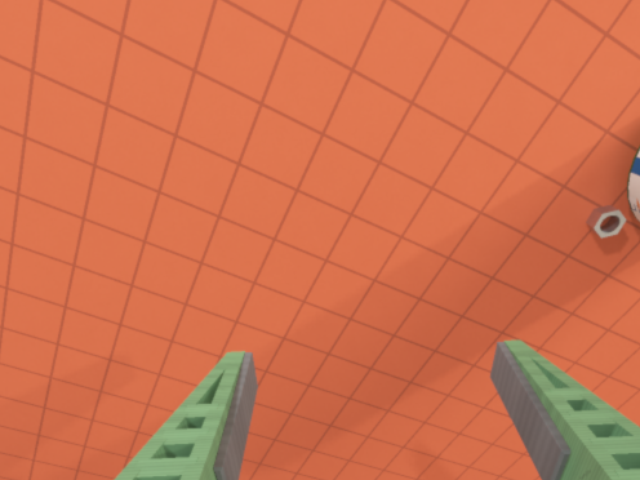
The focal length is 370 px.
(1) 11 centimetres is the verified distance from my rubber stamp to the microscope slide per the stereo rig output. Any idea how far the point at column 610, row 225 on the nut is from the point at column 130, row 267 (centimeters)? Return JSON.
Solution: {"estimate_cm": 17.5}
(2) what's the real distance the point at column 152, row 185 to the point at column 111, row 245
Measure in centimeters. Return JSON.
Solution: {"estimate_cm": 3}
